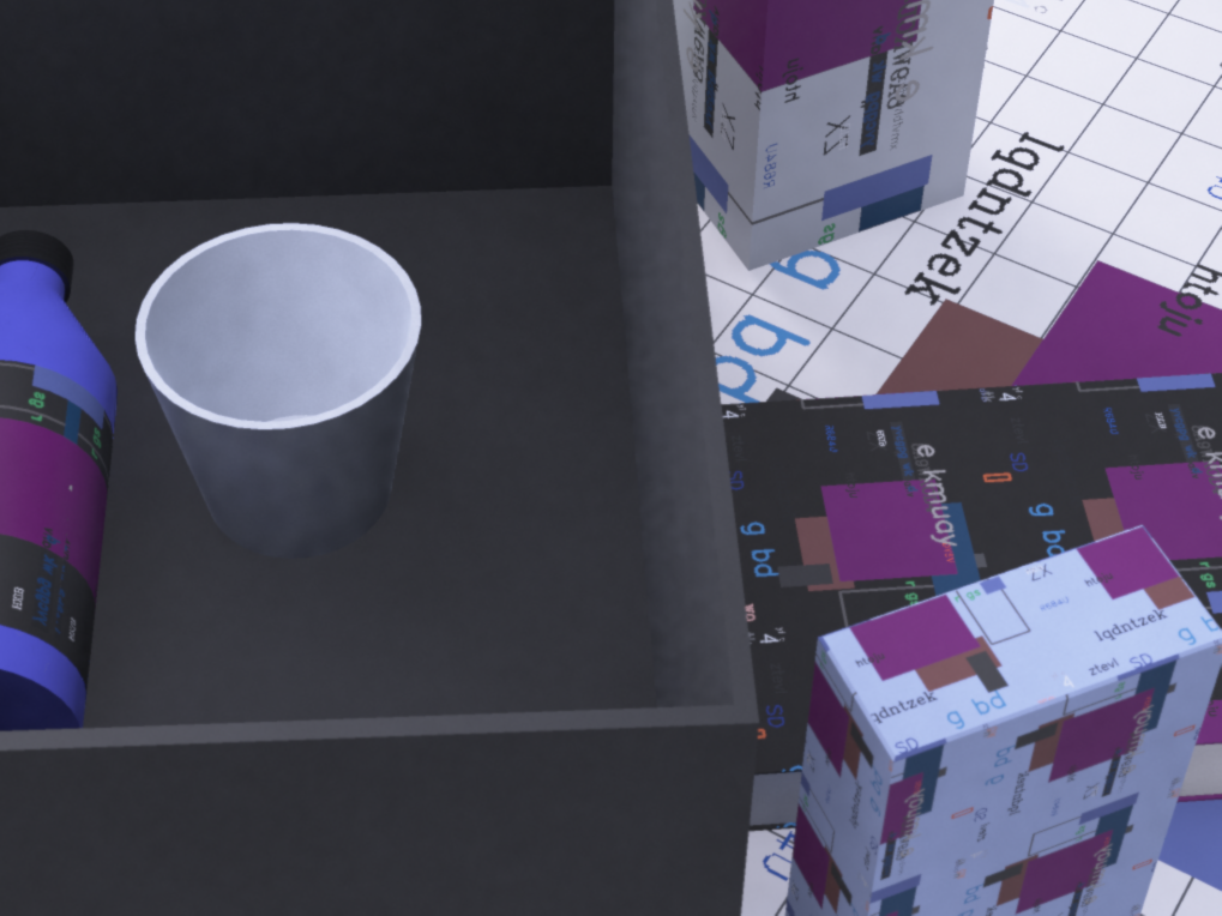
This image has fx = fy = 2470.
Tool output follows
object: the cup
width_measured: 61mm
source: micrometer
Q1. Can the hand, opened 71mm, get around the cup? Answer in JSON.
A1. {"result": true}

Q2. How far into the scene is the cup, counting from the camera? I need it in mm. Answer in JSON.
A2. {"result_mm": 608}

